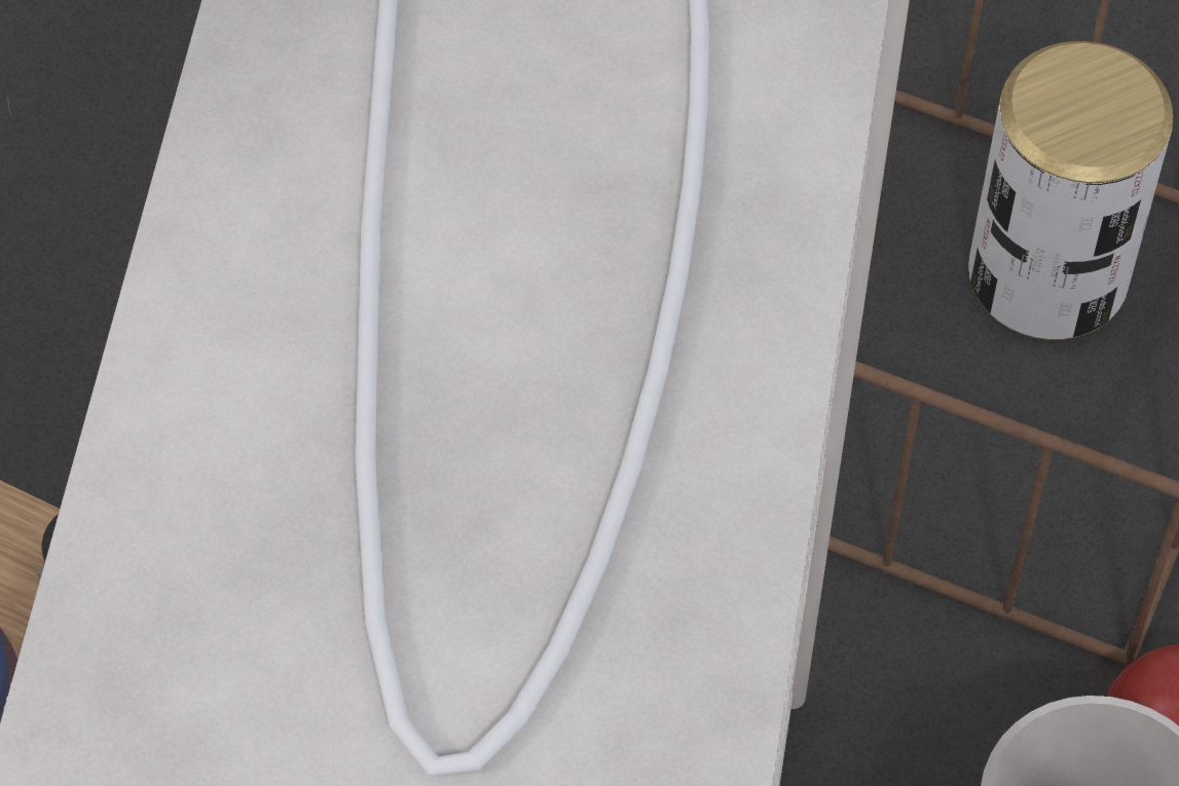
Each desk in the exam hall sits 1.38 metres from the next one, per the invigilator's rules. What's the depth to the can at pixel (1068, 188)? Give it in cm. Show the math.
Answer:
Actual size ~ 6.4 cm
Edges: (987, 170), (1149, 210)
Apparent size = sqrt((1149 - 987)**2 + (210 - 170)**2) = 167 px
Focal length ~ 3350 px
Depth = focal length * actual size / apparent size = 3350 * 6.4 / 167 = 128.4 cm
